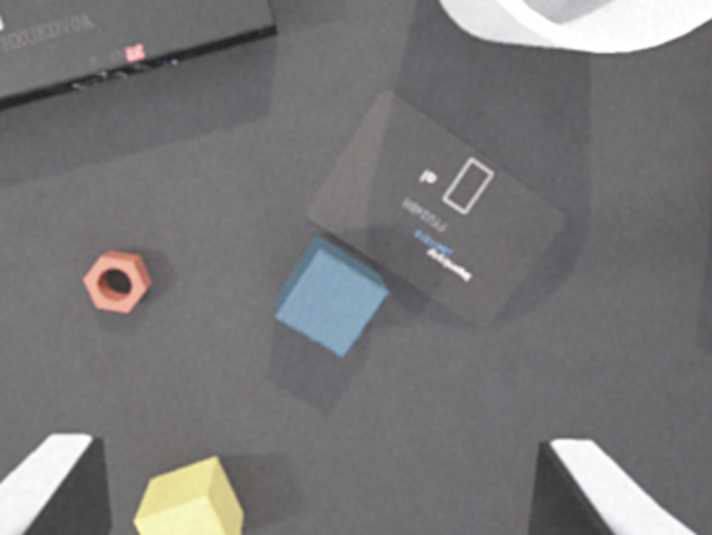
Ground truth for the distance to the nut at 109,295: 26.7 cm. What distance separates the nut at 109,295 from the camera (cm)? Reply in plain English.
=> 26.7 cm, going by the figure you gave.
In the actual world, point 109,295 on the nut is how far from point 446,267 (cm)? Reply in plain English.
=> Straight line: 15.9 cm.
